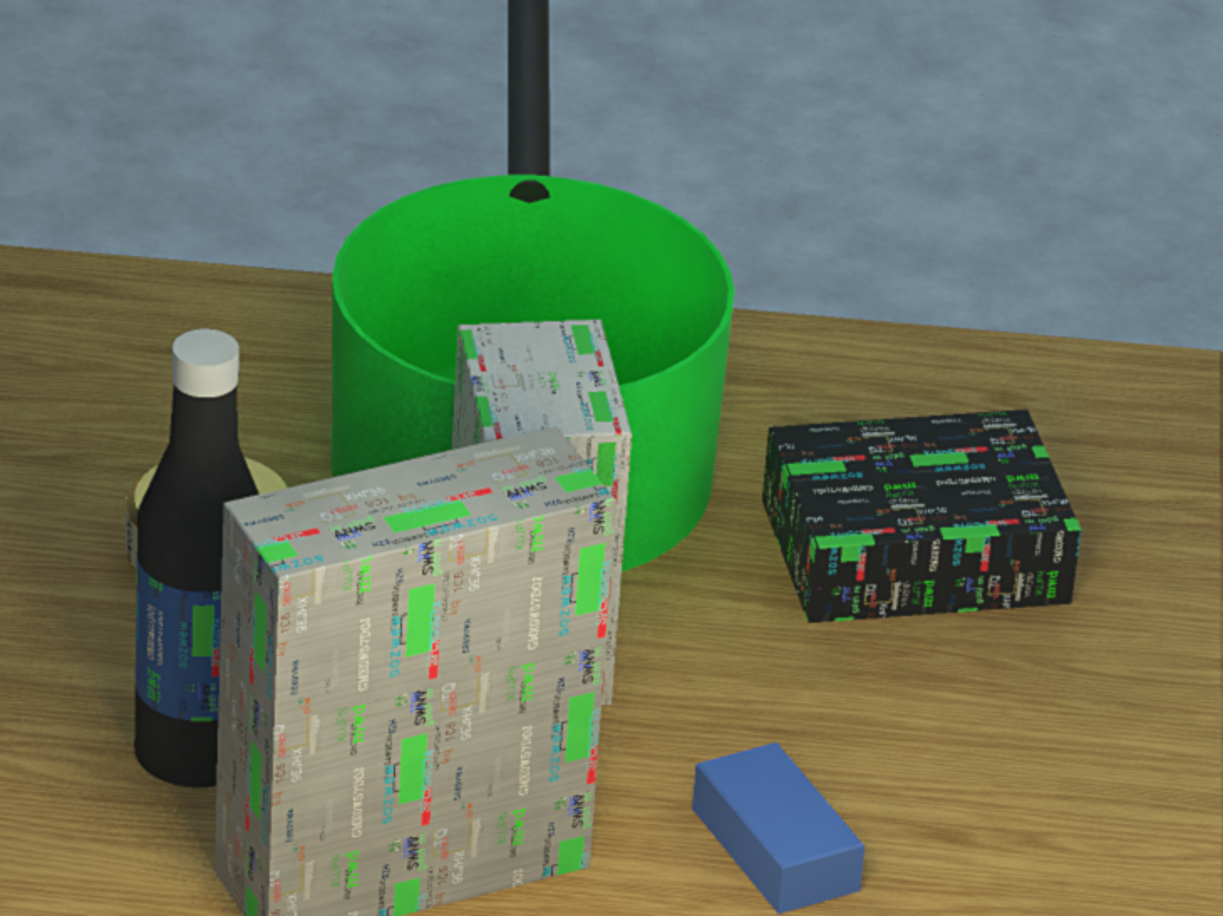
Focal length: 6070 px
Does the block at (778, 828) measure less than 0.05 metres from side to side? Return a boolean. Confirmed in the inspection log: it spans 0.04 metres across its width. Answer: True.
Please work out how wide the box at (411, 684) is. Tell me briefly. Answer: 0.14 metres wide.
